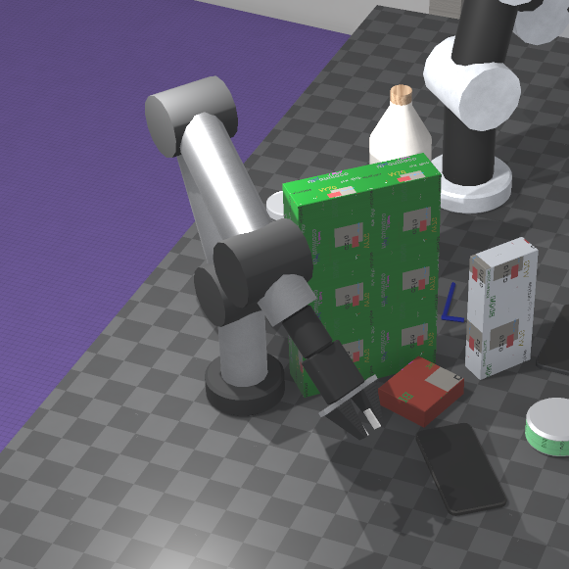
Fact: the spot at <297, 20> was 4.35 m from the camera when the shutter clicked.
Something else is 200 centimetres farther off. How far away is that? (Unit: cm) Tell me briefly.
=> It works out to 635 centimetres.
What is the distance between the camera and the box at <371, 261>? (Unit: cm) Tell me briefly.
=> The box at <371, 261> is at a depth of 186 centimetres.
